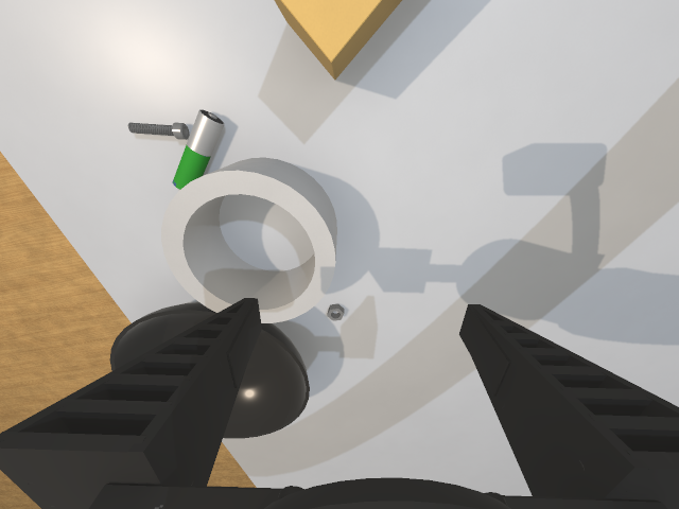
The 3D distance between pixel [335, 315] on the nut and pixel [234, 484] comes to 219.9cm.
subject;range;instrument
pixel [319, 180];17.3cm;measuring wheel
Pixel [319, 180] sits 17.3cm from the camera.
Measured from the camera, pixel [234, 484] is 168cm away.
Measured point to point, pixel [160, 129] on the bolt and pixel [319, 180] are 9.8cm apart.
